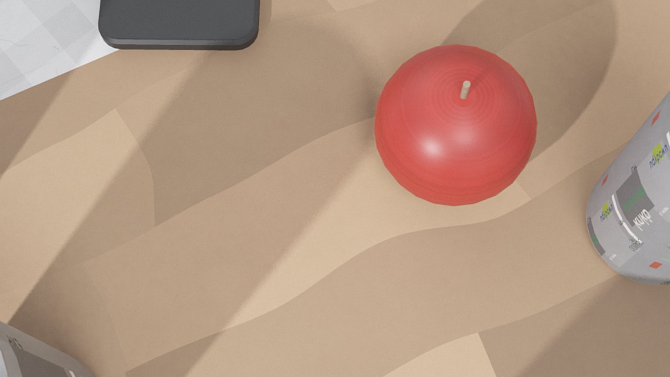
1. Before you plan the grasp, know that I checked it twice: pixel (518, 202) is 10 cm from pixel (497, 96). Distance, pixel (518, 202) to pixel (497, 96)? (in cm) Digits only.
10
